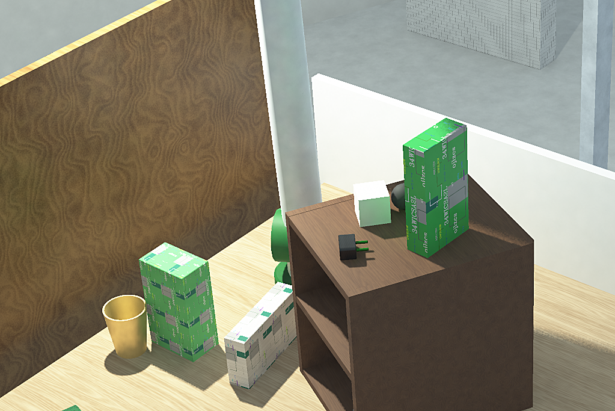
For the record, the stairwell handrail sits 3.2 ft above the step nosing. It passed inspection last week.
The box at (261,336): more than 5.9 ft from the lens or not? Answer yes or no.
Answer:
Yes
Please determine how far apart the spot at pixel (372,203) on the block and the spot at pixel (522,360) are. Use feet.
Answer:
1.1
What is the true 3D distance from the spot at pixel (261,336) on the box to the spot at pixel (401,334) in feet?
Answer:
1.1
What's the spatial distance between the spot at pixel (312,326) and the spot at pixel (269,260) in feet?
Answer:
1.1
